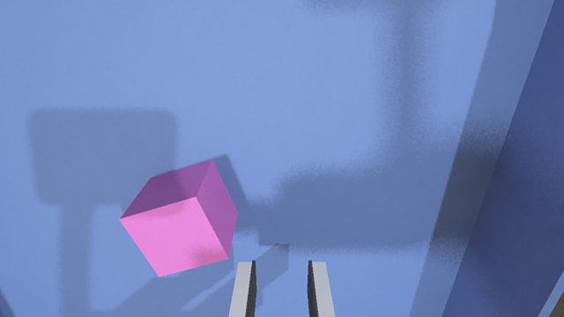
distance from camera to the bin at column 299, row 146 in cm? 15 cm
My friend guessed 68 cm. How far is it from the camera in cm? 15 cm
